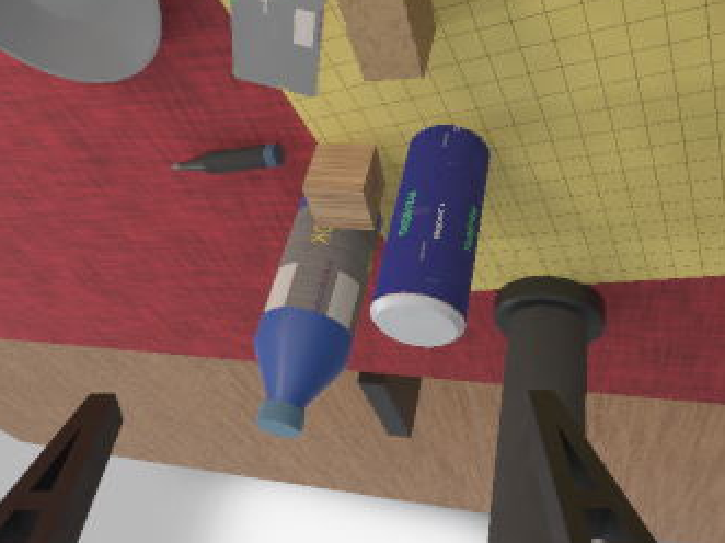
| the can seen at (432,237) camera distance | 368 mm |
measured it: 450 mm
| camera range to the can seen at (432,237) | 450 mm |
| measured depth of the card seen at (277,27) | 470 mm |
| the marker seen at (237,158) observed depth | 580 mm |
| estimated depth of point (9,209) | 777 mm |
